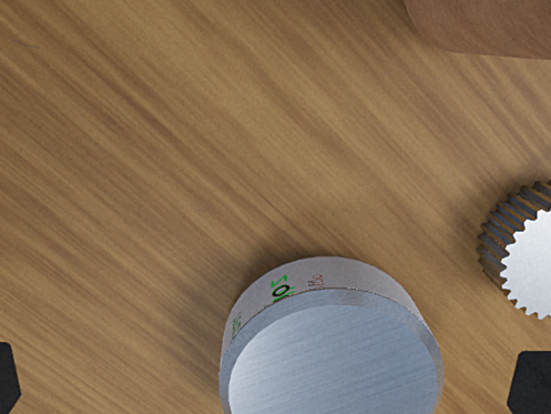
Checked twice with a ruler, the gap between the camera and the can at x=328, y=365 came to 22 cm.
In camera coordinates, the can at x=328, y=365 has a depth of 22 cm.
